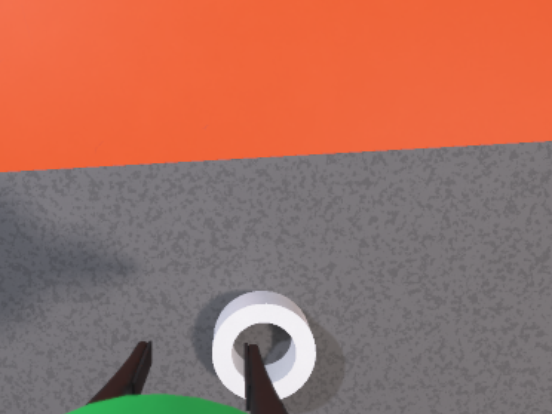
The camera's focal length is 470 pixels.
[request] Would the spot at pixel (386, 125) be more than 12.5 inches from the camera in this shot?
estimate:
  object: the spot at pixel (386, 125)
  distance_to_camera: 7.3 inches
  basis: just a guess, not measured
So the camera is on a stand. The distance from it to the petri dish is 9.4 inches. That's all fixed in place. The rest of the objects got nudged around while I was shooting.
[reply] no
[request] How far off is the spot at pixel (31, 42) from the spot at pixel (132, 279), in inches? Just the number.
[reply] 5.1
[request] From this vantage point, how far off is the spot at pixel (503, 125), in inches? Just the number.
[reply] 9.6
